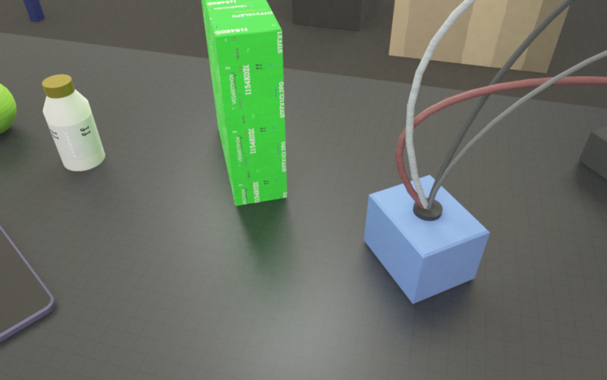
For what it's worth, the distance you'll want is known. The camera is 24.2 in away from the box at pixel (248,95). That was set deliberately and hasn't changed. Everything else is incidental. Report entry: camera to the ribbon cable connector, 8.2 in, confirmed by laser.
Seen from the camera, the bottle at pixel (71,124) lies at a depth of 28.9 in.
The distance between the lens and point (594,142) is 30.1 in.
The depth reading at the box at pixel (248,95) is 24.2 in.
